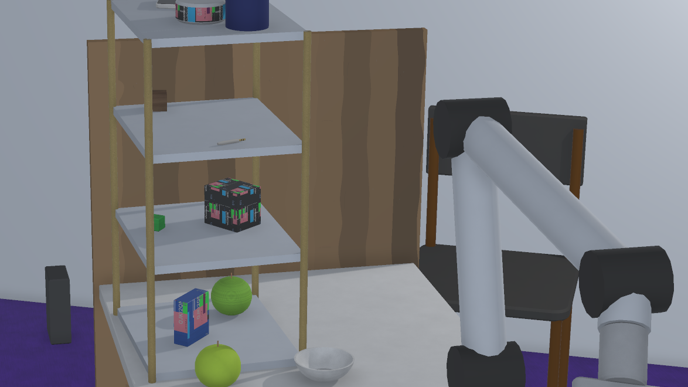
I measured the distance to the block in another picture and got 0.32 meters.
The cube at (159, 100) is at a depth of 3.12 meters.
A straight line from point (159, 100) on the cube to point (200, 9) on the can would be 0.27 meters long.
